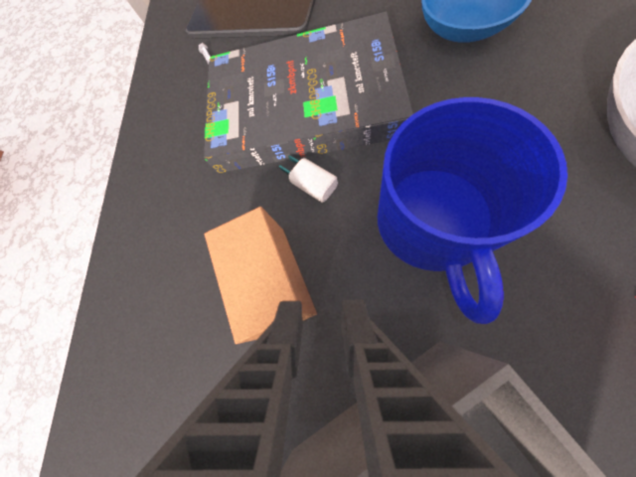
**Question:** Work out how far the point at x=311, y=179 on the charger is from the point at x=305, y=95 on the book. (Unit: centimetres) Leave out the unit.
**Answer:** 8.2

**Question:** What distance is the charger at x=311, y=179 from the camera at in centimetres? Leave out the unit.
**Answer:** 21.5

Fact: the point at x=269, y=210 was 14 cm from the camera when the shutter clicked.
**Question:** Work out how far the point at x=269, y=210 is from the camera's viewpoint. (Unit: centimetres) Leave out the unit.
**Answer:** 14

